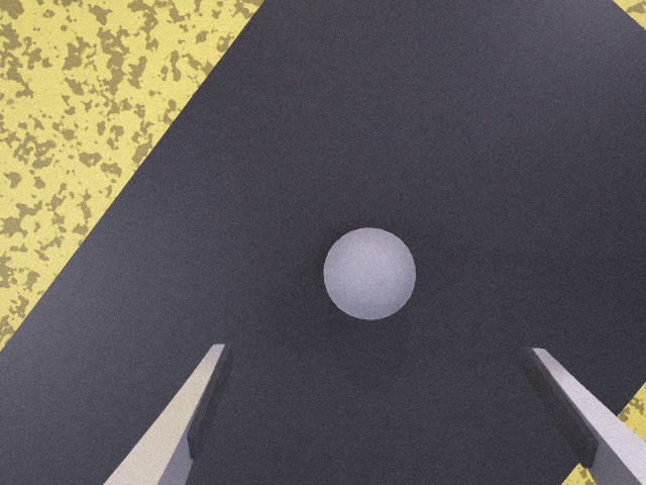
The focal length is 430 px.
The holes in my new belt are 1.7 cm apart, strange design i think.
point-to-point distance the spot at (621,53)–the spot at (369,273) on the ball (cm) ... 16.5
